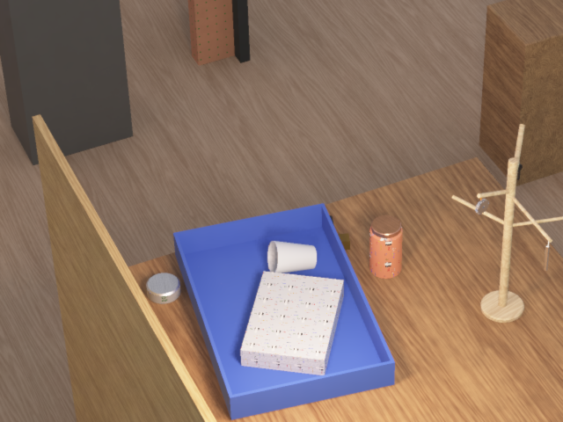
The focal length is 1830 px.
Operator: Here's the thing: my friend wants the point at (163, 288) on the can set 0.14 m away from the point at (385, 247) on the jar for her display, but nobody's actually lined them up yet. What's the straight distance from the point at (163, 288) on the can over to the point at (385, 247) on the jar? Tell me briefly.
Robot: Estimated: 0.57 m.
